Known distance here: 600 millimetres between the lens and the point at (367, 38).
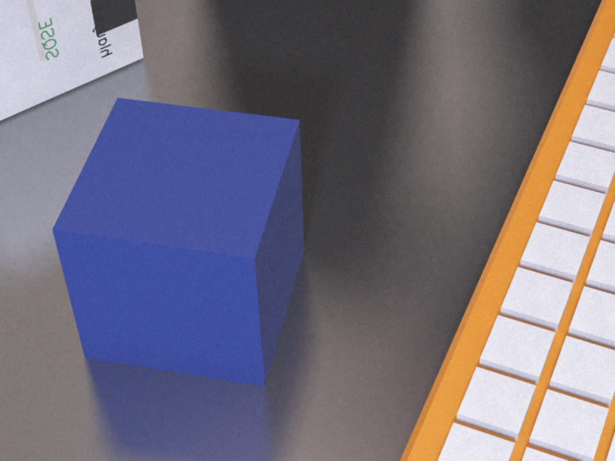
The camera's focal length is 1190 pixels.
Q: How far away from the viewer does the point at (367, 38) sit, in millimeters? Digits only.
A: 600
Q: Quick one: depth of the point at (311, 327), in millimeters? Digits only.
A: 471
